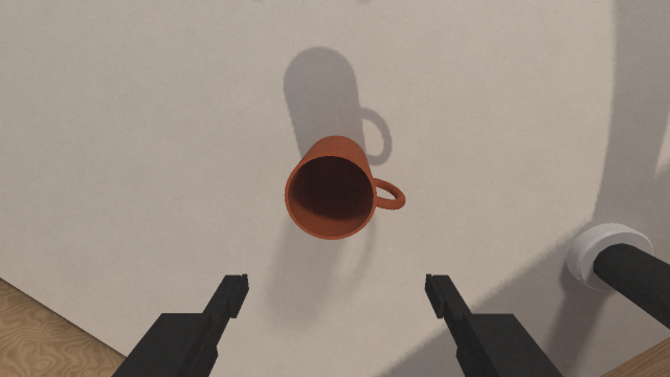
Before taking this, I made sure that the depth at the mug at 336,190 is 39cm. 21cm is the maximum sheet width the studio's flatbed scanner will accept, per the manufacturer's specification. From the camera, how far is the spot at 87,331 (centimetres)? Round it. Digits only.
50
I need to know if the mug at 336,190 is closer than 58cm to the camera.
Yes.
